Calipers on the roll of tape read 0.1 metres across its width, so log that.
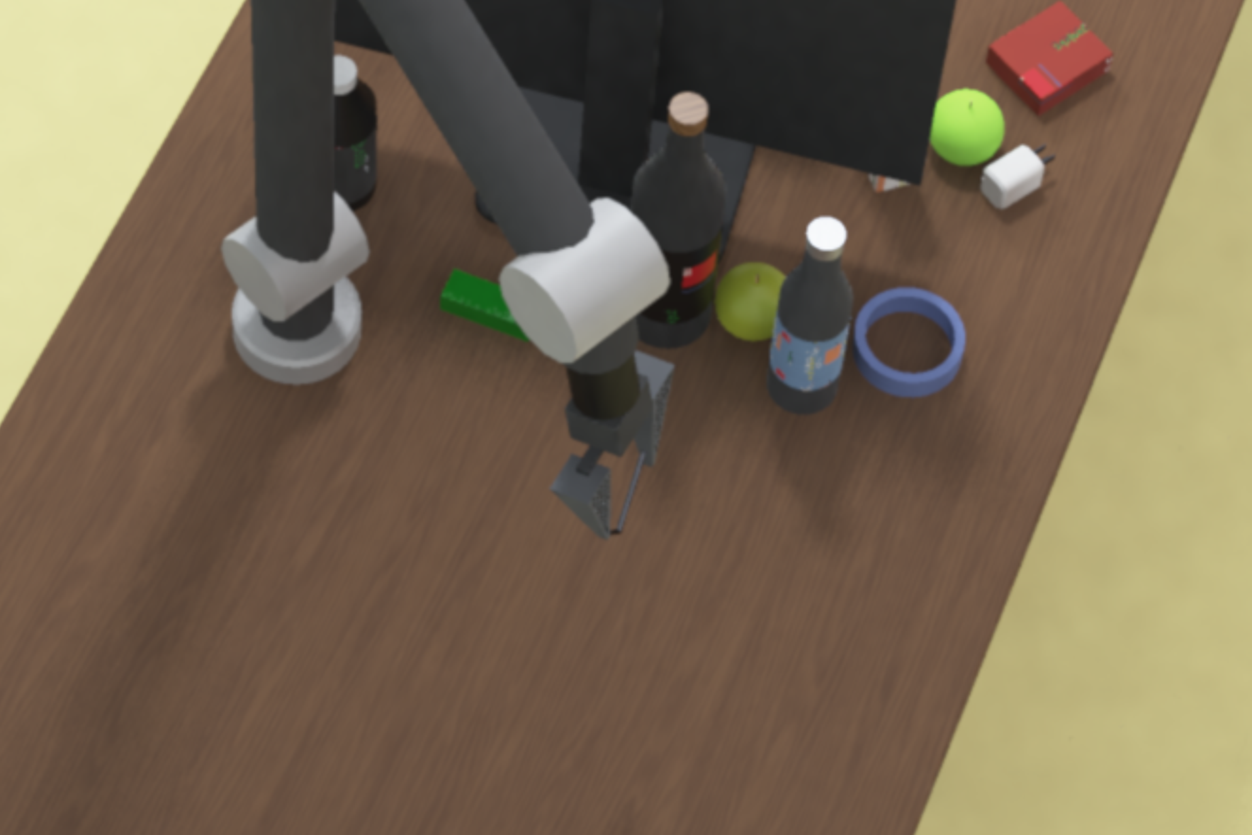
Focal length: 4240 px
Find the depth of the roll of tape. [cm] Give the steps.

Real size ≈ 10.0 cm (given)
Edge pixels: (854, 333), (962, 351)
Size in the image = √((962 − 854)² + (351 − 333)²) = 109 px
Depth = focal length × real size / size in the image = 4240 × 10.0 / 109 = 389.0 cm
